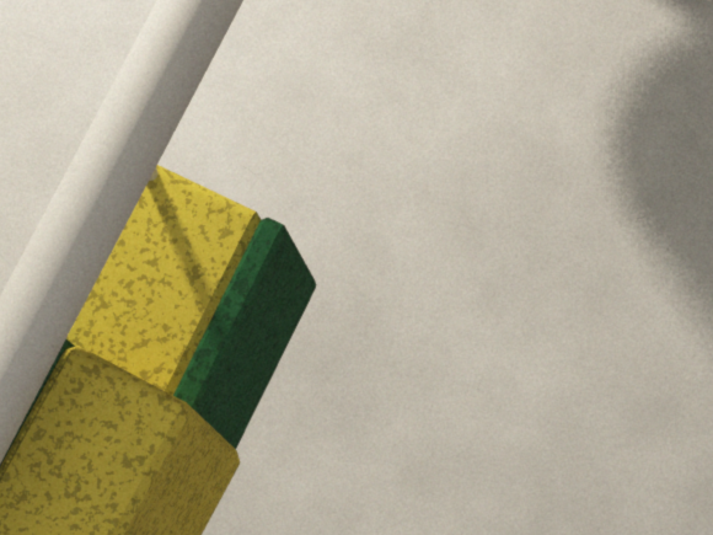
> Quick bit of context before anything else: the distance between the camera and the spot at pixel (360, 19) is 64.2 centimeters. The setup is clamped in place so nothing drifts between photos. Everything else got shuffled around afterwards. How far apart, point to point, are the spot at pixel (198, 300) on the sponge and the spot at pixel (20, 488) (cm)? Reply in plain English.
It comes to 4.4 centimeters.
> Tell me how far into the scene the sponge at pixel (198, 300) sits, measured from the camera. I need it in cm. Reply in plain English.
Depth: 43 centimeters.
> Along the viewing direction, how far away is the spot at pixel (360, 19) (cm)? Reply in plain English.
The stated value is 64.2 centimeters.
